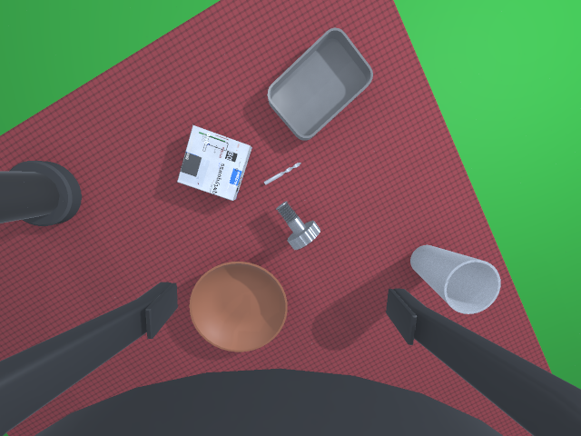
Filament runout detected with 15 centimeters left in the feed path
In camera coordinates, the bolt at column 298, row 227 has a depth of 35.6 centimeters.
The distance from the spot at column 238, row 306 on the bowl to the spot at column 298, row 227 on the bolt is 16.3 centimeters.
